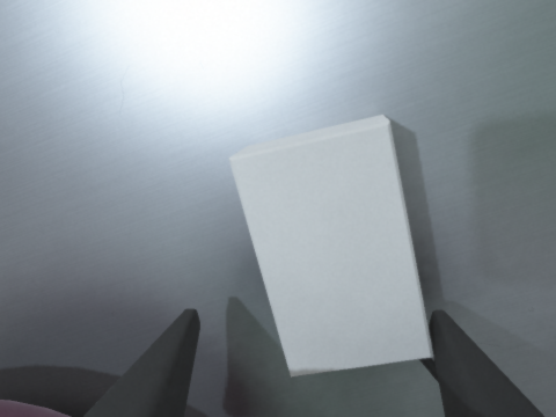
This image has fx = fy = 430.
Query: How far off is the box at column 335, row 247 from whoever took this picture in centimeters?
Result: 11.5
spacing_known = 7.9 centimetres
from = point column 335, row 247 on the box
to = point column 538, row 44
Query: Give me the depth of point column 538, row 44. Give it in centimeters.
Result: 11.5
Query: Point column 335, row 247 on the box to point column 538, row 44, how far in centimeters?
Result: 7.9
